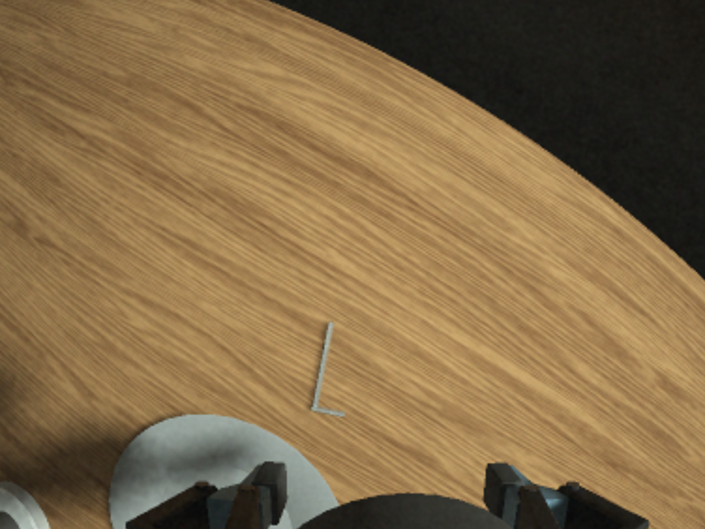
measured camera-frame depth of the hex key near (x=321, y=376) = 32.1 cm
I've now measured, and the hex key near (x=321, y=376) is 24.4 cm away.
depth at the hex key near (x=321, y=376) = 24.4 cm
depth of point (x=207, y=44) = 26.4 cm
